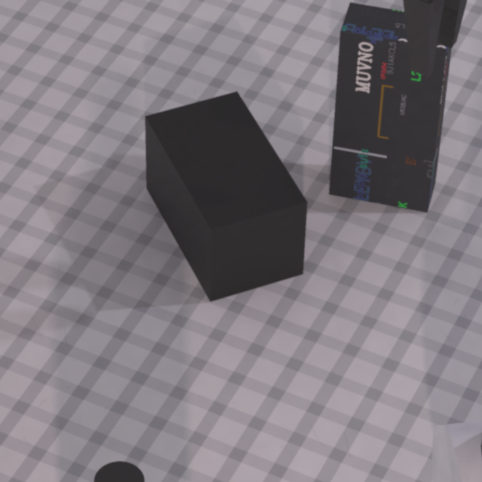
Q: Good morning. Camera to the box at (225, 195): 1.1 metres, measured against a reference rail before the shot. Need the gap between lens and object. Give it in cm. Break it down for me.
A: Depth = 110.0 cm, as given
There's nothing to calculate: the depth is 110.0 cm.
